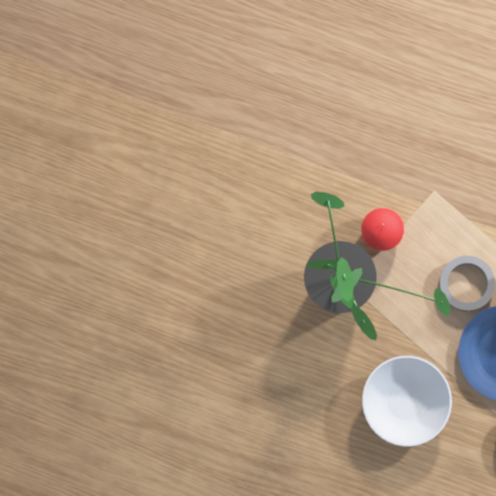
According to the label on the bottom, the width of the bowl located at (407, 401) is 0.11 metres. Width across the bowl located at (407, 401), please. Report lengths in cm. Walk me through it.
True size ≈ 11.0 cm (as stated)
So the width is 11.0 cm.
